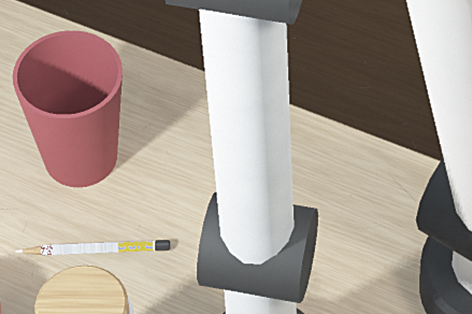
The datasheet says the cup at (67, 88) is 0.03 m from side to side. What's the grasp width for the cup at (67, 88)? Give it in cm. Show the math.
True size: about 3.0 cm (your figure)
So the width is 3.0 cm.
